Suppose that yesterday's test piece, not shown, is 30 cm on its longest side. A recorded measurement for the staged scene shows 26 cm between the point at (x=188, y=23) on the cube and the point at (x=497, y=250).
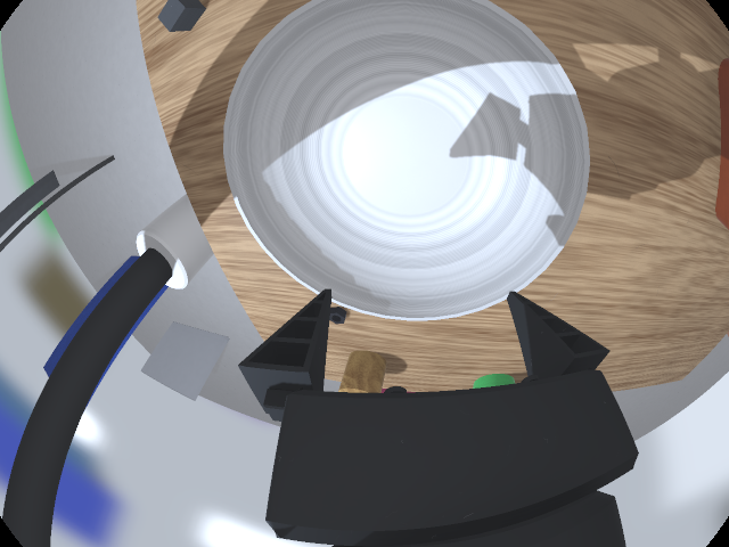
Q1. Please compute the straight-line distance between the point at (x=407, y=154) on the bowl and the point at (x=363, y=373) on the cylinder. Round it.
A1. 23 cm

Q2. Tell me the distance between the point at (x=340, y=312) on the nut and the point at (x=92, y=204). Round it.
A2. 254 cm

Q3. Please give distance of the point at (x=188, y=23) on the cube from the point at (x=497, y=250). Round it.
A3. 26 cm

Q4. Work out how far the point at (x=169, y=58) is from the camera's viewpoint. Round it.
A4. 12 cm

